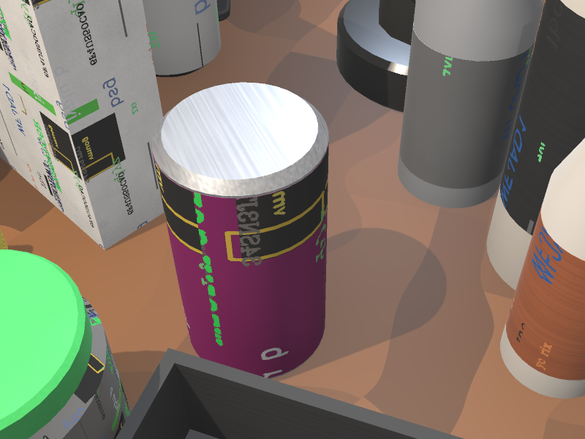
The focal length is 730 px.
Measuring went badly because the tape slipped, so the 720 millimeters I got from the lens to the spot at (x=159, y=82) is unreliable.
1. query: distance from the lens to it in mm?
506
